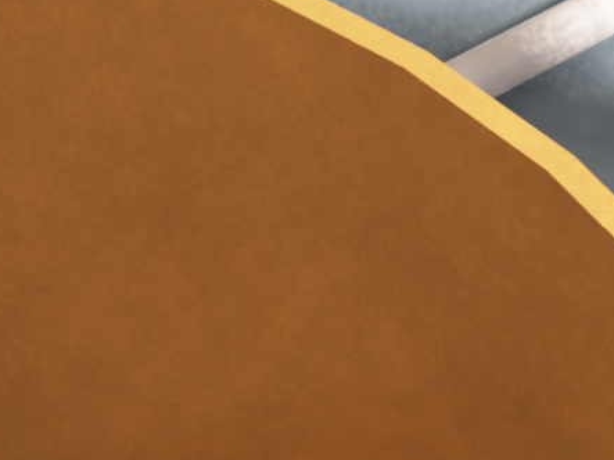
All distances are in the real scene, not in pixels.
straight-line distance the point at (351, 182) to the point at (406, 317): 14 millimeters
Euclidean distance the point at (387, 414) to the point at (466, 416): 12 millimeters
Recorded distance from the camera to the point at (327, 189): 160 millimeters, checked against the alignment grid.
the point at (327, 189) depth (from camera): 160 millimeters
